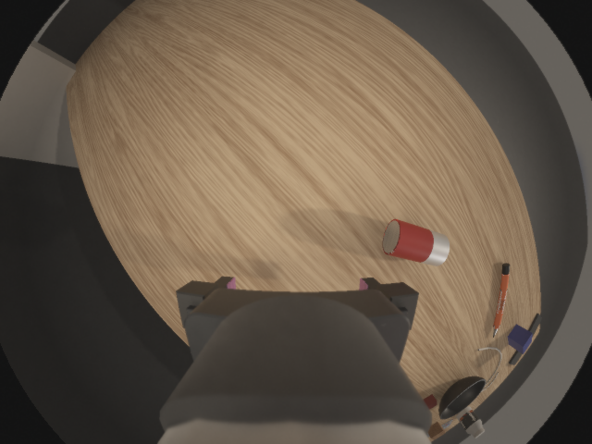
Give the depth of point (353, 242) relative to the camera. Roughly 18.1 centimetres.
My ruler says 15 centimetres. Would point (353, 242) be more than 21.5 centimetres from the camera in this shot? no
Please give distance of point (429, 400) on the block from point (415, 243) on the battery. Straight line: 26.1 centimetres.
